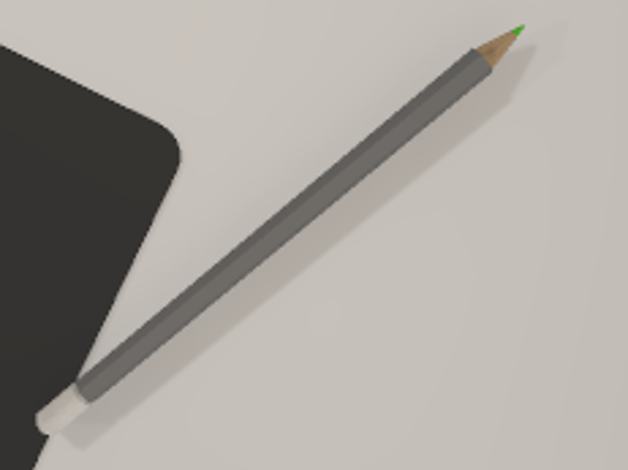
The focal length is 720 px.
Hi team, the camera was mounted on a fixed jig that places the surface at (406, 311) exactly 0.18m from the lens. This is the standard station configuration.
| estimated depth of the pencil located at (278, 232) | 0.164m |
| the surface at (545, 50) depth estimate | 0.168m |
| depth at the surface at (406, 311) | 0.18m |
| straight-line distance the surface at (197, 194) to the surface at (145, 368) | 0.046m |
